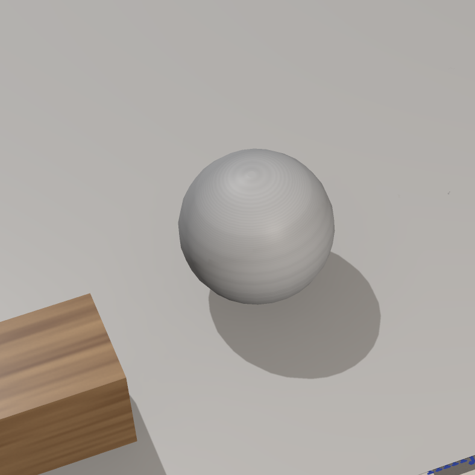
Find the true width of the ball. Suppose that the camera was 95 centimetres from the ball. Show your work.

Distance from the camera = 95.0 cm (given)
Edges: (186, 260), (326, 193)
Span in the image = √((326 − 186)² + (260 − 193)²) = 155 px
Focal length ≈ 2400 px
Real span = distance from the camera × span in the image / focal length = 95.0 × 155 / 2400 = 6.1 cm
